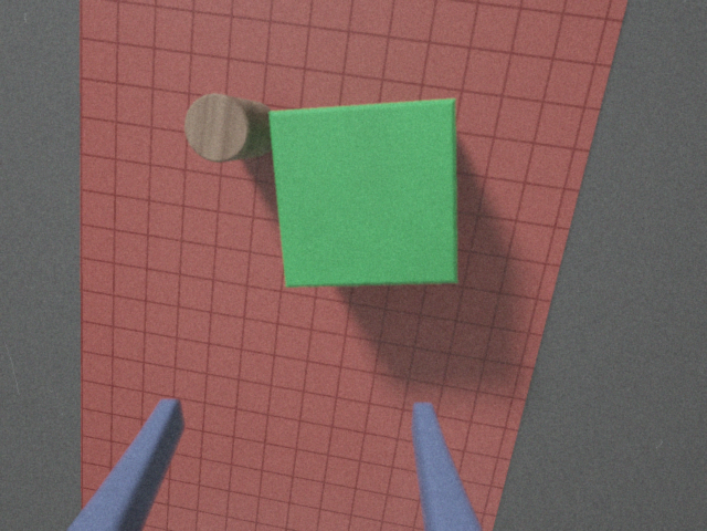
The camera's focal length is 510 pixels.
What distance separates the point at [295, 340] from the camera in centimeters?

22.7 centimeters

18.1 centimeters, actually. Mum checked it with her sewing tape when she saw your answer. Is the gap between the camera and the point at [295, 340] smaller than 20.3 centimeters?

Yes

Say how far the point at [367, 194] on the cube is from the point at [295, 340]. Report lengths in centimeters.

7.7 centimeters

